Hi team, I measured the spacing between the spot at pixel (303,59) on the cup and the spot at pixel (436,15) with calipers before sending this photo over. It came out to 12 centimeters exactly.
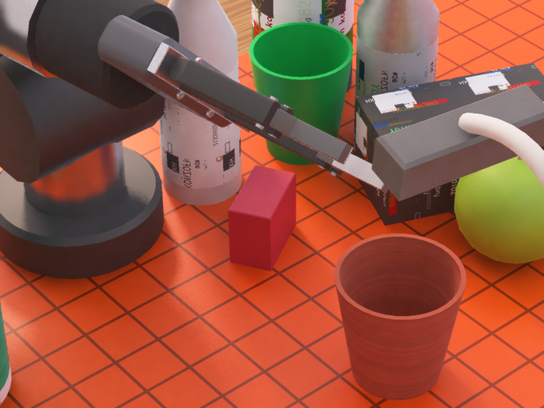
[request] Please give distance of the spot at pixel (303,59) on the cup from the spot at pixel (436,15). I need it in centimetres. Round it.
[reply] 12 centimeters
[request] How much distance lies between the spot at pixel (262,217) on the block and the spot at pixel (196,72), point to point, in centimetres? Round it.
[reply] Straight line: 30 centimeters.
